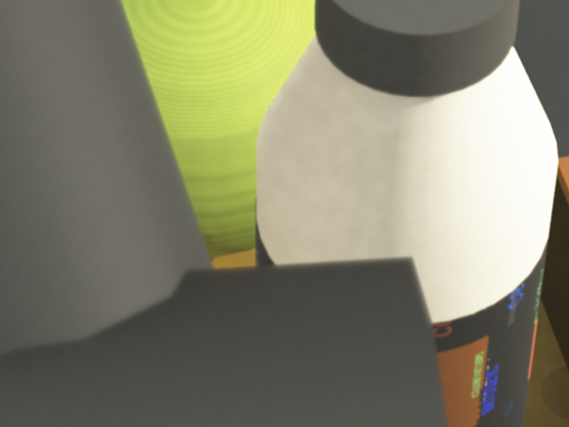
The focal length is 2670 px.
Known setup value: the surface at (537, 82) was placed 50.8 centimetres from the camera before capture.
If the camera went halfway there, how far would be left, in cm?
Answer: 25.4 centimetres.
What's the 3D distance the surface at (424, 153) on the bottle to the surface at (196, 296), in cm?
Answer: ~14.8 centimetres.
